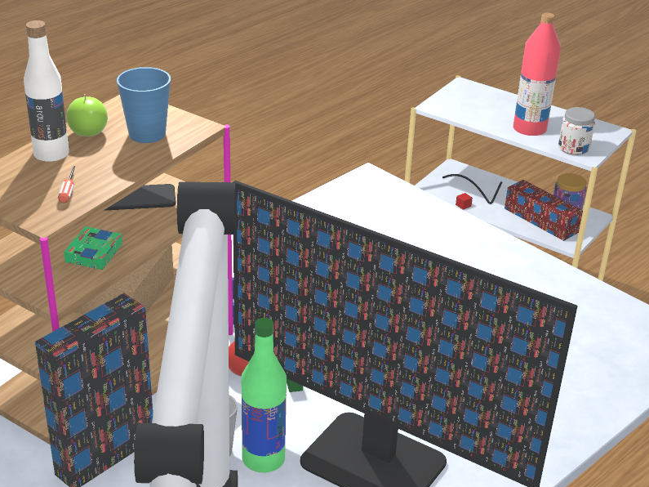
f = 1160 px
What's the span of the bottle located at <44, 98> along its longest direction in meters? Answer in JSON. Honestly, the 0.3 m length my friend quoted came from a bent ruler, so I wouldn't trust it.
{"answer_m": 0.24}

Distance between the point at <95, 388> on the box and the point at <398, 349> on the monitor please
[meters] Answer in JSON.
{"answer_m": 0.5}

